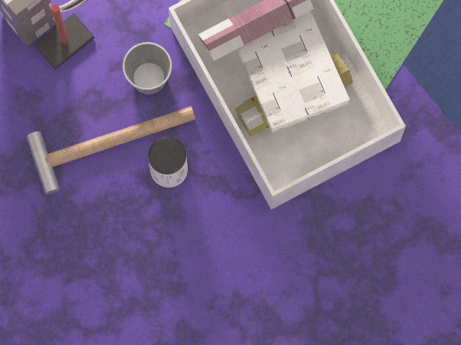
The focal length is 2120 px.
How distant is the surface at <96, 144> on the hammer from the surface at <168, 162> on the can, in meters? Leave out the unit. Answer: 0.17
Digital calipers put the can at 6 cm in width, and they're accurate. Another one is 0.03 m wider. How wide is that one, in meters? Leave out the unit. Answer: 0.09
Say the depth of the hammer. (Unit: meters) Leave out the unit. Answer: 3.52
